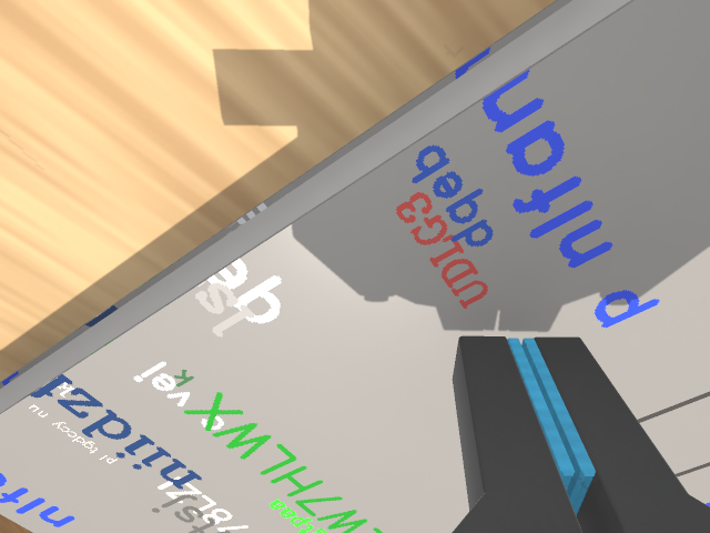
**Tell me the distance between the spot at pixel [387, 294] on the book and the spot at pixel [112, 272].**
7.3 centimetres

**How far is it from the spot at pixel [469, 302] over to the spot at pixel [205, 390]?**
6 centimetres

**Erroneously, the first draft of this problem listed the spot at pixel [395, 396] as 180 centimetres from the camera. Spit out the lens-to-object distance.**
10.6 centimetres

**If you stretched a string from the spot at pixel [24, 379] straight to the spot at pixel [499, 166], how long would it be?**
13.3 centimetres

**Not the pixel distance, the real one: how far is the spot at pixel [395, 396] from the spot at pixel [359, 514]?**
4.5 centimetres

